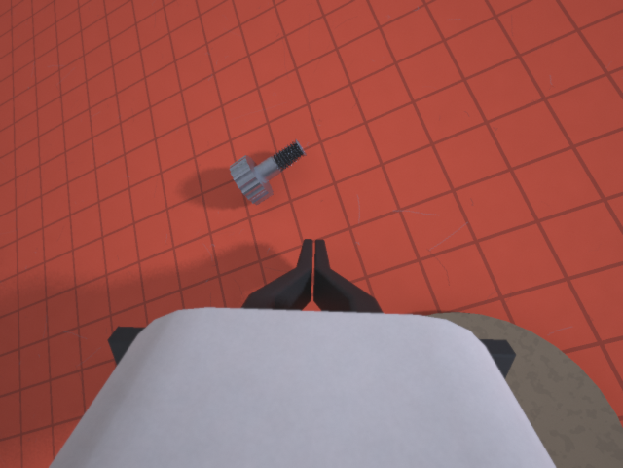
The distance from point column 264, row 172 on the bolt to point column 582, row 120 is 14.1 centimeters.
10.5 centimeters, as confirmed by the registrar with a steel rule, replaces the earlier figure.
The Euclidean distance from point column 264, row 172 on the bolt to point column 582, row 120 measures 10.5 centimeters.
